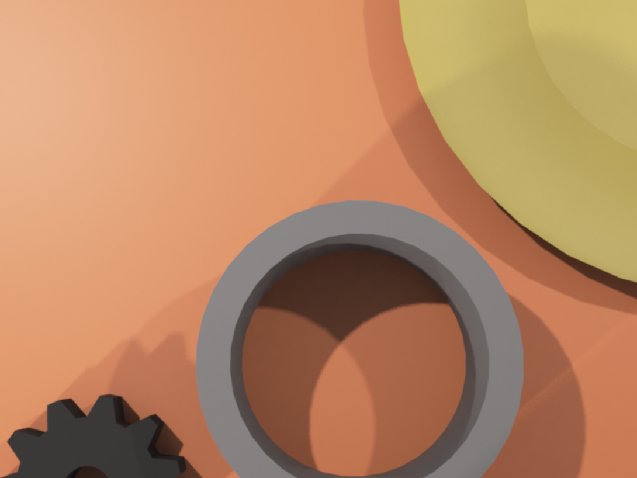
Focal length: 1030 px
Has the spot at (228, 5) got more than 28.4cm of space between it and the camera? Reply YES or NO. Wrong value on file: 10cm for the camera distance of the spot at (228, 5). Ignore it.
YES

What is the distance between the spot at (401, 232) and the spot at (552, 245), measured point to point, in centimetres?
7.4cm

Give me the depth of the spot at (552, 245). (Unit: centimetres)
35.3cm

